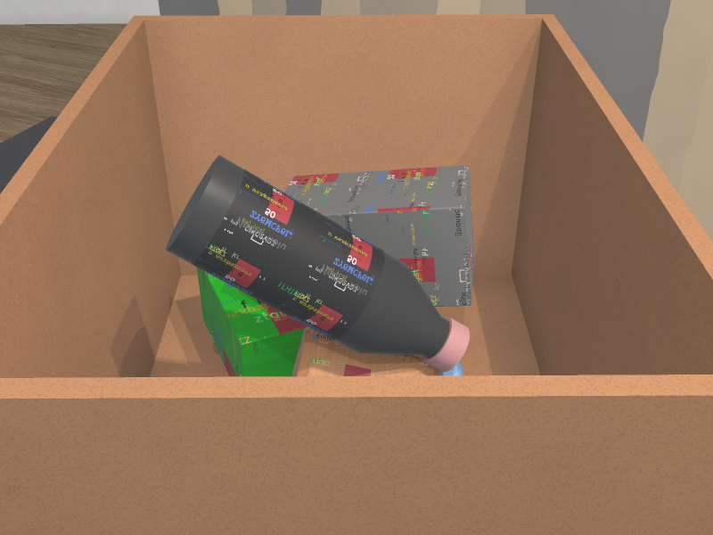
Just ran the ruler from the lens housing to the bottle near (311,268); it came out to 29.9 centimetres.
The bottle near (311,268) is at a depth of 29.9 centimetres.
